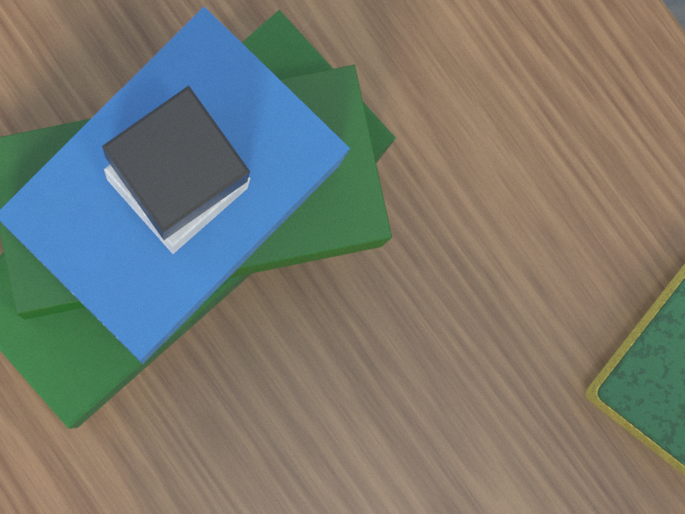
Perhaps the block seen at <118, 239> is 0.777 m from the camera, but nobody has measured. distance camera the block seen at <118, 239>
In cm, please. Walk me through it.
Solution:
Physical size ≈ 9.0 cm
Edges: (68, 289), (279, 79)
Size in the image = √((279 - 68)² + (289 - 79)²) = 298 px
Focal length ≈ 2240 px
Depth = focal length × physical size / size in the image = 2240 × 9.0 / 298 = 67.7 cm
